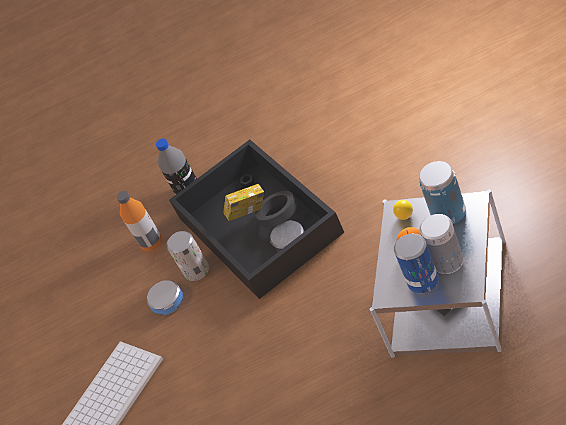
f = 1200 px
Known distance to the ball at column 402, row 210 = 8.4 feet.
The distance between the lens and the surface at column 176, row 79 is 11.3 feet.
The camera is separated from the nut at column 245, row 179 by 10.1 feet.
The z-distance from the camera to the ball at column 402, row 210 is 8.4 feet.
